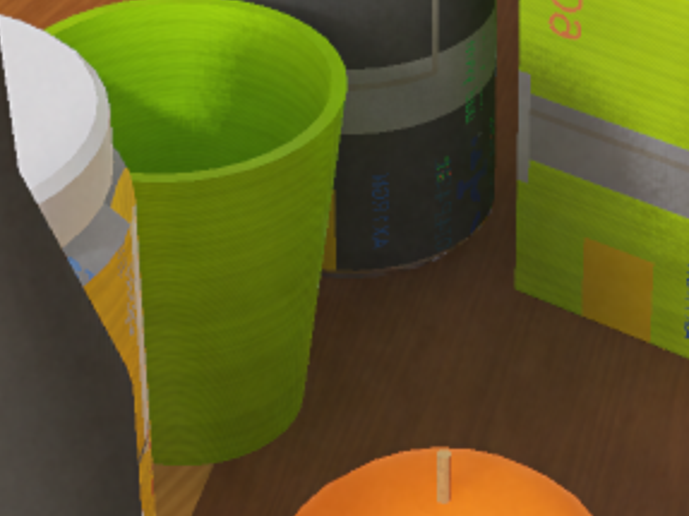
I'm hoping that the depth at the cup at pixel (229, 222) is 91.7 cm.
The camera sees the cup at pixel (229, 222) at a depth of 65.6 cm.
